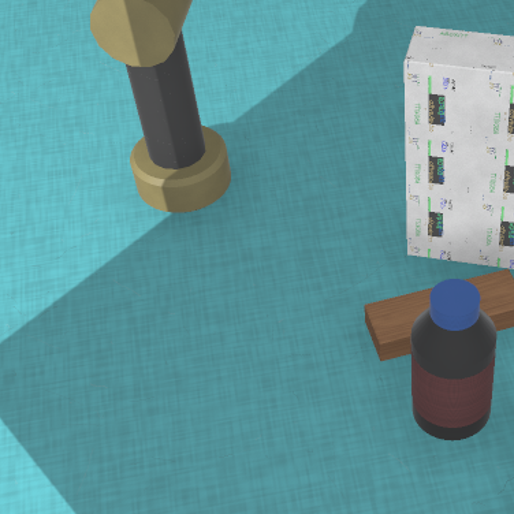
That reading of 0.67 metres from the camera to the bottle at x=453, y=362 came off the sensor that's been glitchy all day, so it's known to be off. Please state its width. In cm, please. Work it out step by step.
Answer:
Distance ≈ 66.3 cm
Opposite edges: (412, 359), (494, 359)
Span in pixels = 494 − 412 = 82 px
Focal length ≈ 1080 px
Physical span = distance × span in pixels / focal length = 66.3 × 82 / 1080 = 5.0 cm
